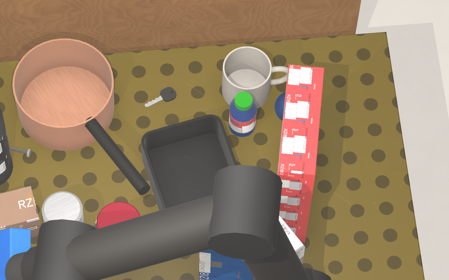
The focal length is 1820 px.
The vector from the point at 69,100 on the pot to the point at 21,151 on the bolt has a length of 13 centimetres.
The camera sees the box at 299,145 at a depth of 282 centimetres.
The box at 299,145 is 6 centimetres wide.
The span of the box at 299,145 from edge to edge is 6 centimetres.
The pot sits 327 centimetres from the camera.
